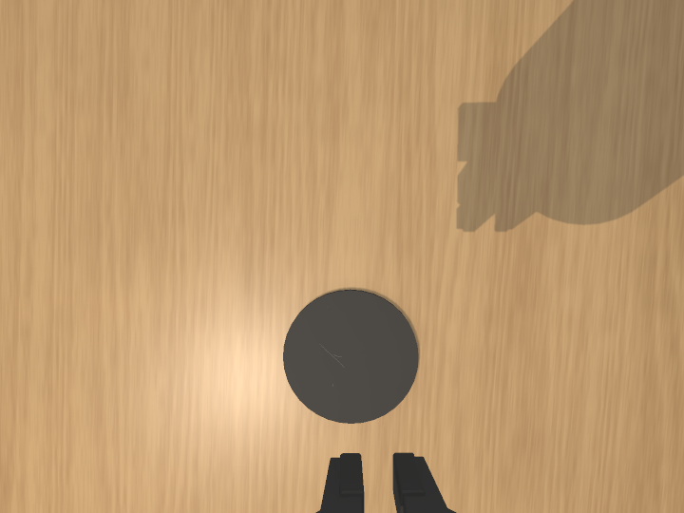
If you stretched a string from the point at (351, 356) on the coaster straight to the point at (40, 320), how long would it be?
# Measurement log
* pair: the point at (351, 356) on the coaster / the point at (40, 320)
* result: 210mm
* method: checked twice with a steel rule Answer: 210mm.
